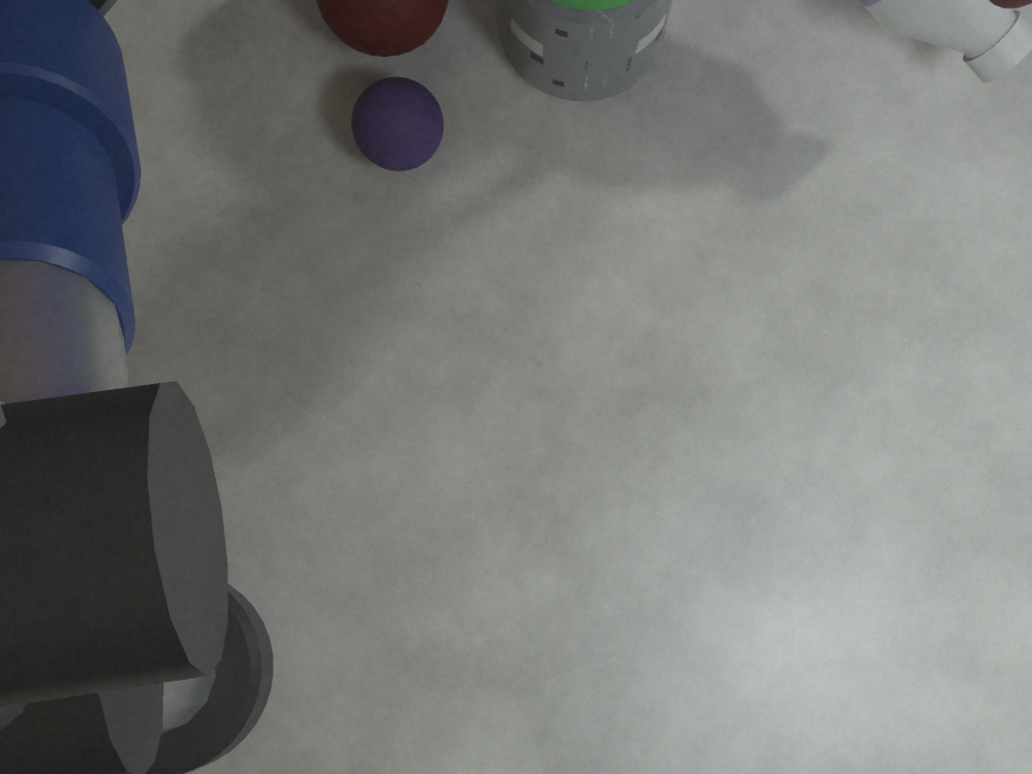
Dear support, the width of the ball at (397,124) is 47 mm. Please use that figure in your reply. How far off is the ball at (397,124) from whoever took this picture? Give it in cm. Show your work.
True size ~ 4.7 cm (as stated)
Edge pixels: (351, 124), (442, 124)
Size in pixels = 442 - 351 = 91 px
Focal length ~ 1290 px
Distance from the camera = focal length * true size / size in pixels = 1290 * 4.7 / 91 = 66.6 cm
